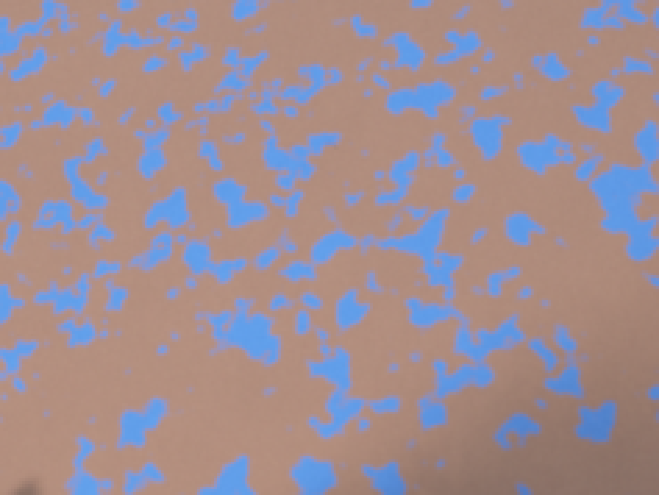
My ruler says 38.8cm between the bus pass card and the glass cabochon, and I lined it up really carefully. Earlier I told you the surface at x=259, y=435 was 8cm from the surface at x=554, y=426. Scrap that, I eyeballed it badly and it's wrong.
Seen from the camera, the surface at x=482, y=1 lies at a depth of 26.3cm.
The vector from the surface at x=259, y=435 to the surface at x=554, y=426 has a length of 6.5cm.
